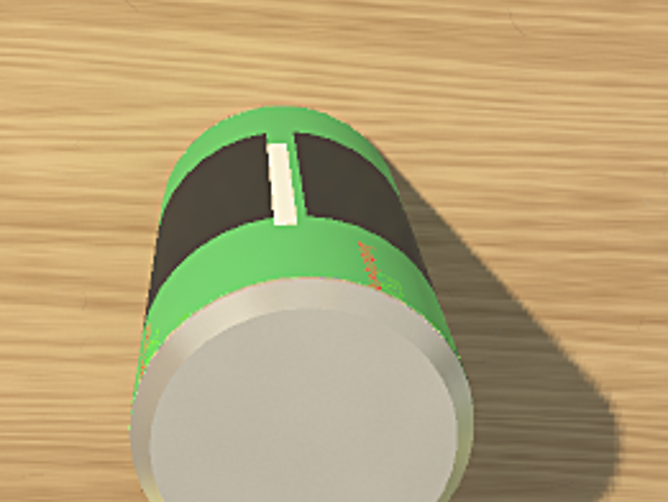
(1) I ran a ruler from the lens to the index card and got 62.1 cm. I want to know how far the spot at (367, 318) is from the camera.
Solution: 21.7 cm
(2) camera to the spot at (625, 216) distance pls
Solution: 34.7 cm
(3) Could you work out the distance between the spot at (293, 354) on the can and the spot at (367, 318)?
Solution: 1.5 cm
